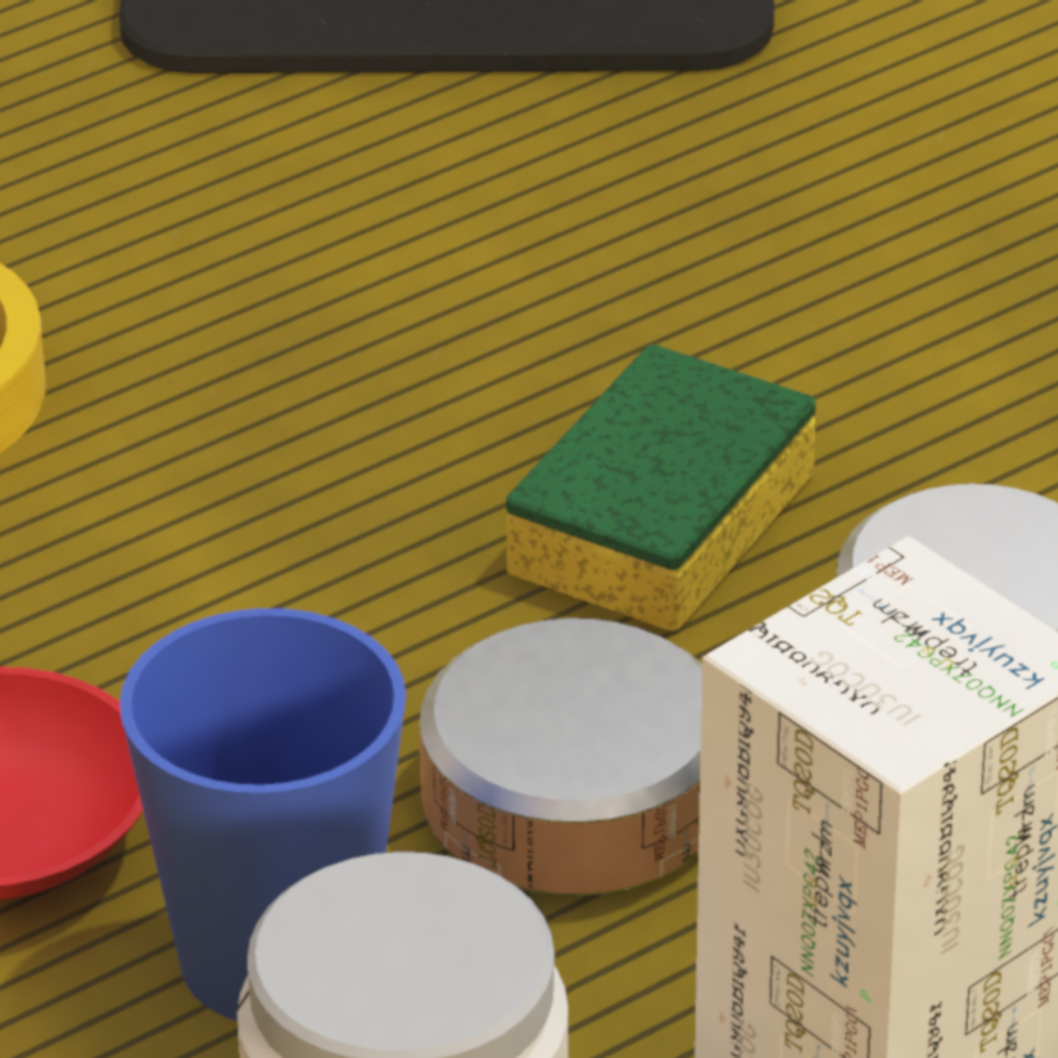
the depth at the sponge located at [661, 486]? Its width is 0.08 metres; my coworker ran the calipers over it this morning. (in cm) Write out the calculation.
Actual span ~ 8.0 cm, as given
Endpoints: (582, 416), (742, 555)
Span in the image = sqrt((742 - 582)**2 + (555 - 416)**2) = 212 px
Focal length ~ 5180 px
Distance = focal length * actual span / span in the image = 5180 * 8.0 / 212 = 195.5 cm
